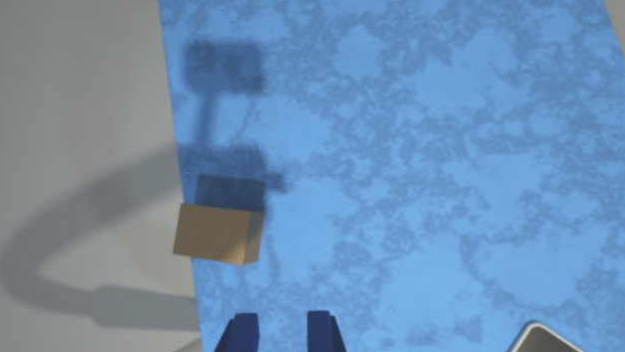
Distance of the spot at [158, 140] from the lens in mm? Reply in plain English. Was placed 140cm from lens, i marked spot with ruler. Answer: The stated value is 1400 mm.
